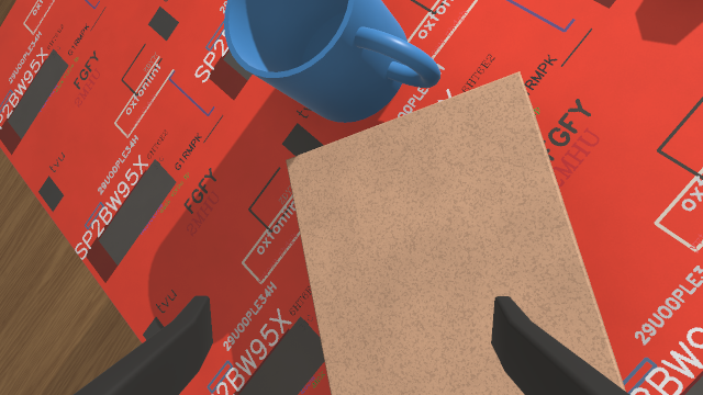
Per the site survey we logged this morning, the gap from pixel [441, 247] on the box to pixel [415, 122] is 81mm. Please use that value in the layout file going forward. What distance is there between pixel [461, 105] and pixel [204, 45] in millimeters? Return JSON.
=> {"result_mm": 297}
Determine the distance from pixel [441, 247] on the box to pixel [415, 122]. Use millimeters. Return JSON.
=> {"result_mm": 81}
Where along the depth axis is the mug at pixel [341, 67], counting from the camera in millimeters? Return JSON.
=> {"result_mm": 349}
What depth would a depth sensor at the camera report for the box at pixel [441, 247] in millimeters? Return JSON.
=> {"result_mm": 317}
